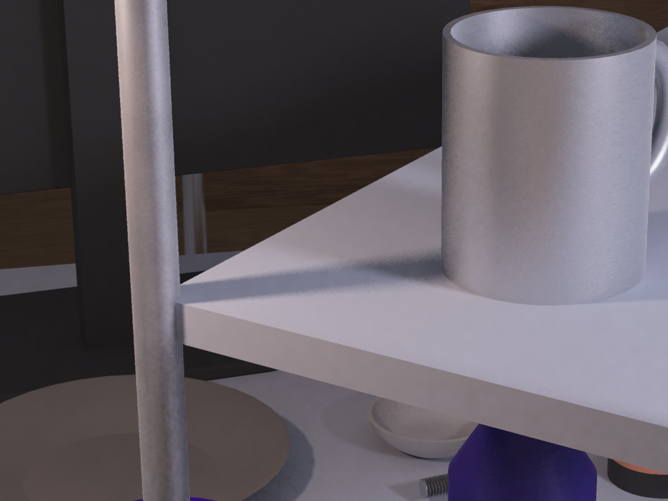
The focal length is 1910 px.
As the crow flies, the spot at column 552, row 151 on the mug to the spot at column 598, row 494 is 42.5 cm.
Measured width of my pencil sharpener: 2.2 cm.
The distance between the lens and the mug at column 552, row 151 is 68.2 cm.
